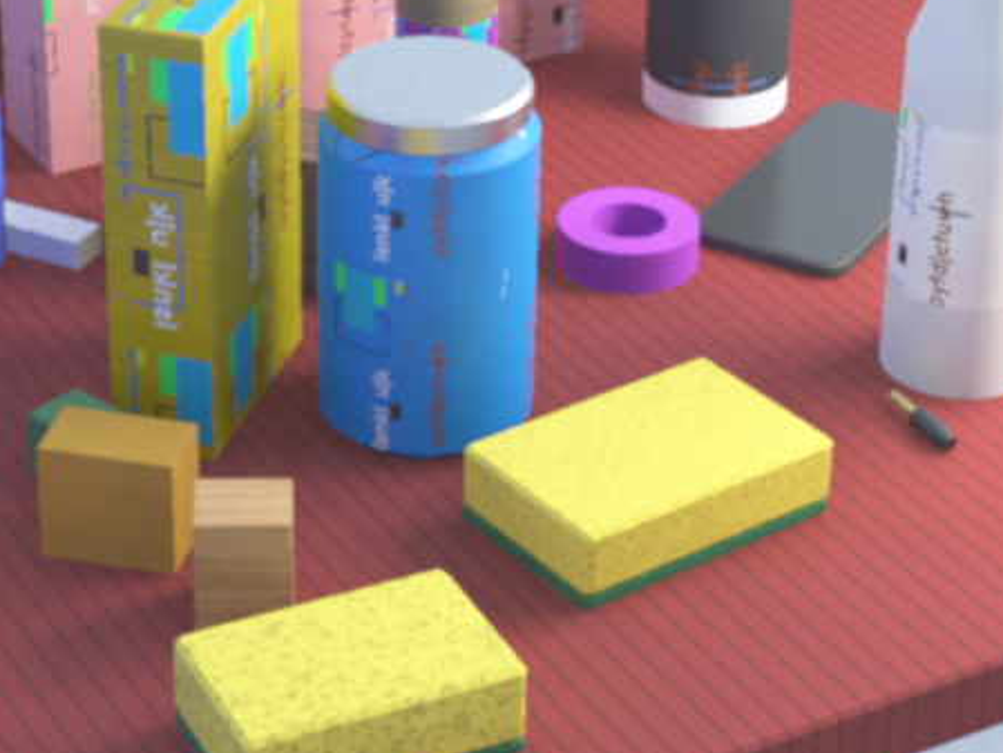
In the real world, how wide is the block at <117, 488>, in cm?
5.6 centimetres, roughly.
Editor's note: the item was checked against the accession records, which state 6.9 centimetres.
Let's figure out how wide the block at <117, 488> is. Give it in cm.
No need to estimate: it's 6.9 centimetres.
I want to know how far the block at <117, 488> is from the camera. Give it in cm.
136.7 centimetres from the camera.
